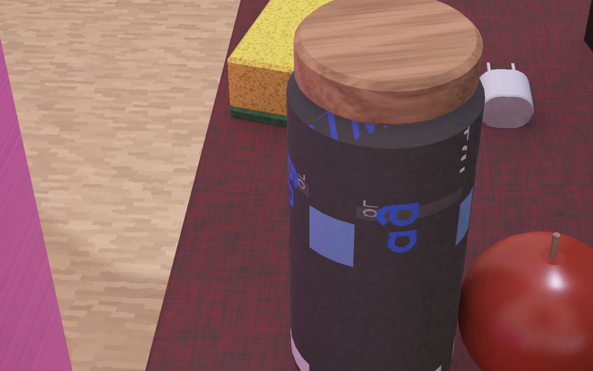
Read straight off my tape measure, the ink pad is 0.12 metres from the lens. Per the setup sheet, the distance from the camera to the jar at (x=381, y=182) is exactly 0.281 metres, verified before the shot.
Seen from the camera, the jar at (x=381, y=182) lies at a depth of 0.281 metres.
